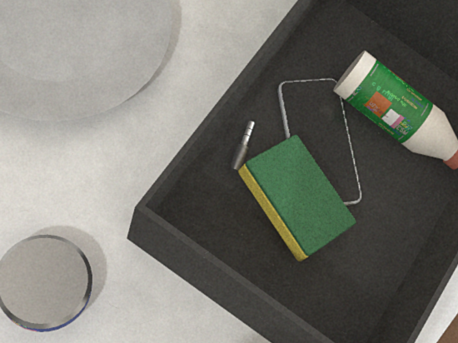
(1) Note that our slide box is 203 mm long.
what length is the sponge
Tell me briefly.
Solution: Looks like 109 mm.
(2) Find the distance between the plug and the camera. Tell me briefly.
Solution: Approximately 777 mm.
